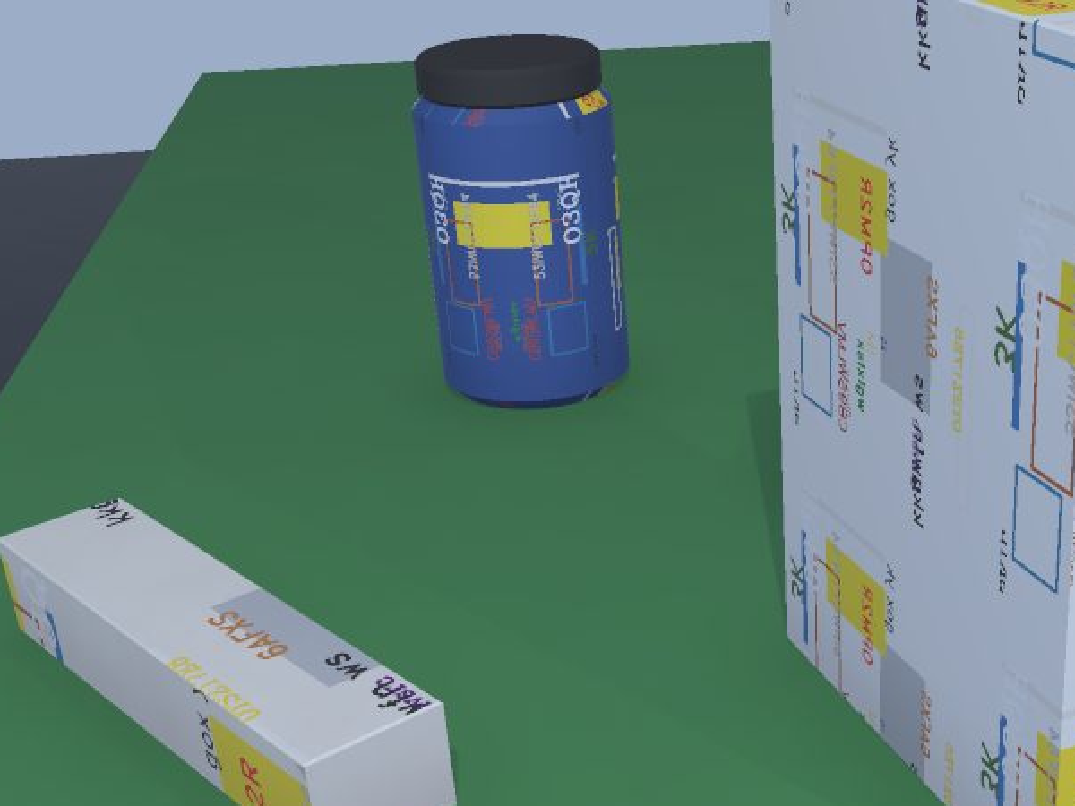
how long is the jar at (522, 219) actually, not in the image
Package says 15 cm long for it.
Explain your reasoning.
Real span ≈ 15.0 cm (given)
There's nothing to calculate: the length is 15.0 cm.
